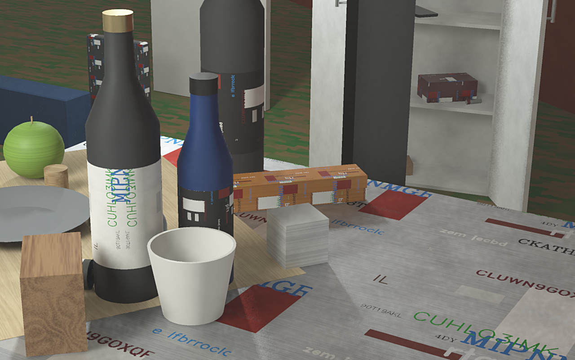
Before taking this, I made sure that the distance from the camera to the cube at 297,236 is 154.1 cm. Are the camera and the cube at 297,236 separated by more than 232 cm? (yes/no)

No

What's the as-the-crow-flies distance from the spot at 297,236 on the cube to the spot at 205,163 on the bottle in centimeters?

20.6

